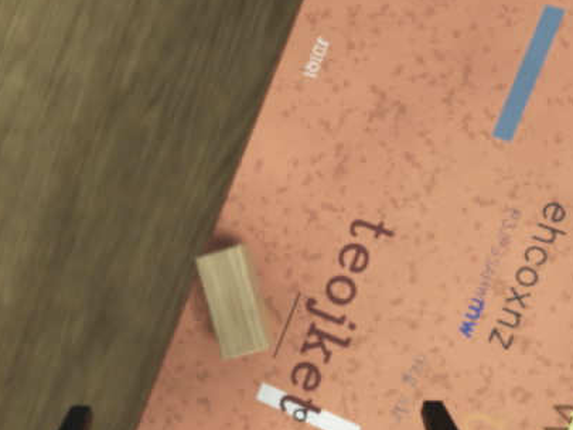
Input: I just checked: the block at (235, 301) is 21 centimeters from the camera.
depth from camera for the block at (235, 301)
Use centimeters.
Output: 21 centimeters.
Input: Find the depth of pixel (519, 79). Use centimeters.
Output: 21.6 centimeters.
